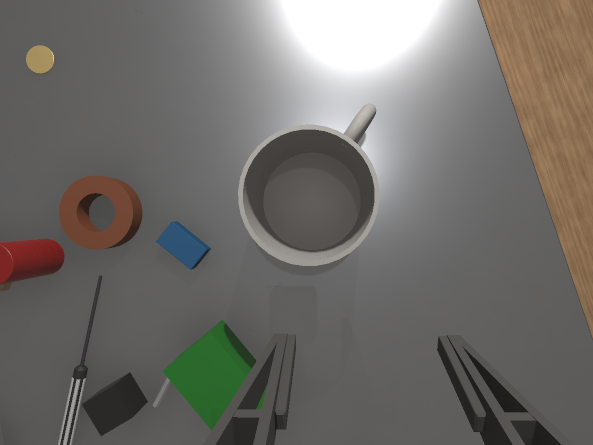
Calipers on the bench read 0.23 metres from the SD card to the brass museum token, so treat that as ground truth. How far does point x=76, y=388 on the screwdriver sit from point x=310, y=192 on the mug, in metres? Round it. Somewhere around 0.26 metres.
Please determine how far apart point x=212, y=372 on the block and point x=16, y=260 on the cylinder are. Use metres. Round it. Around 0.17 metres.
